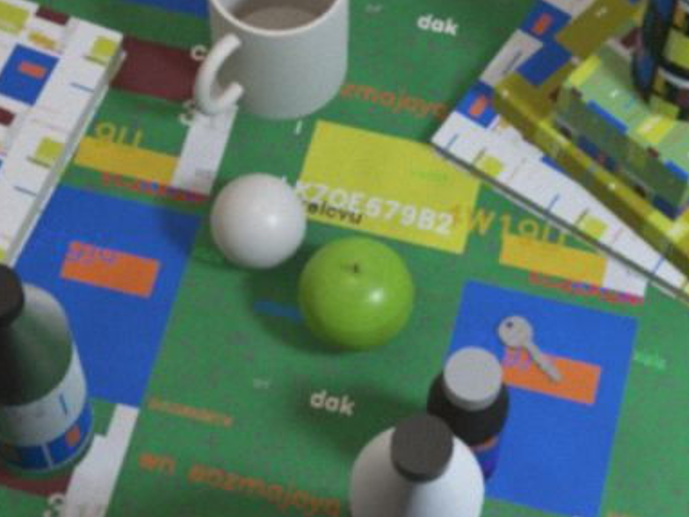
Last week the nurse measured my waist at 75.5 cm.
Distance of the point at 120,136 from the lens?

Roughly 120.6 cm.

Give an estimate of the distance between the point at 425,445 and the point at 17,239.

36.1 cm

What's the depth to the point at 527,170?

It's 118.1 cm away.

